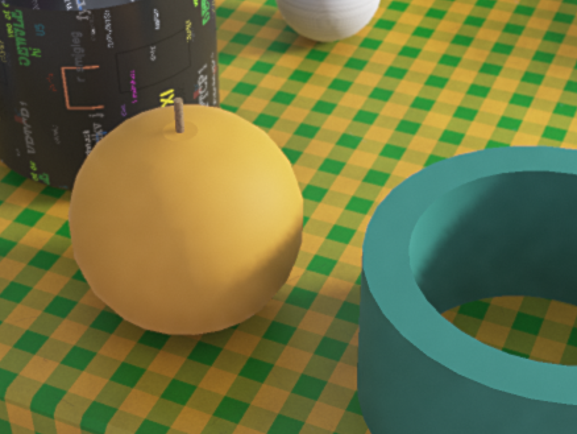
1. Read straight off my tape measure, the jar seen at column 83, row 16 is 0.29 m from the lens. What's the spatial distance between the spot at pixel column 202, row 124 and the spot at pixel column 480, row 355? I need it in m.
0.082 m.
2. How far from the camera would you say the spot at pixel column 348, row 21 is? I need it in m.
0.374 m.
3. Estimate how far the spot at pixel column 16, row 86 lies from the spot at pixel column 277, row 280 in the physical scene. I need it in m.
0.09 m.
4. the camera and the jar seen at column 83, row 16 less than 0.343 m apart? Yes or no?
Yes.
